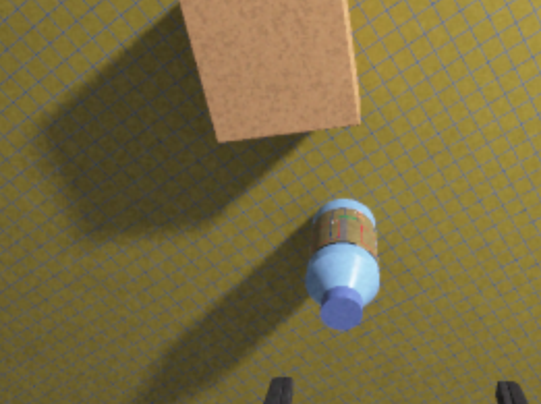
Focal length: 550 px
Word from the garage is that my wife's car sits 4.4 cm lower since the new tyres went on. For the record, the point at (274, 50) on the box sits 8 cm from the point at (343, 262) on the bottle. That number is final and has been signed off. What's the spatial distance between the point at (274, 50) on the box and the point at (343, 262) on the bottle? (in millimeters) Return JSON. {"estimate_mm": 80}
